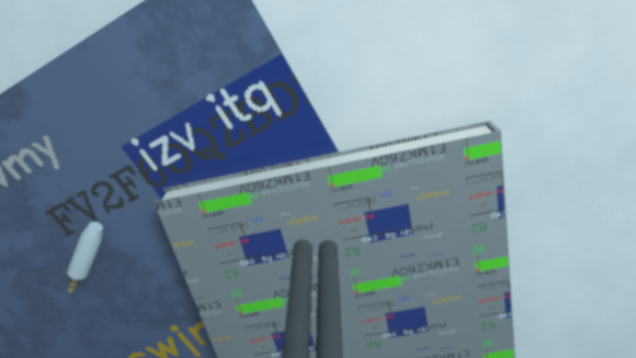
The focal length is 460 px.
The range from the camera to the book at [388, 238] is 9 inches.
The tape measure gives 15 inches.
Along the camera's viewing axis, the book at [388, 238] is 15 inches out.
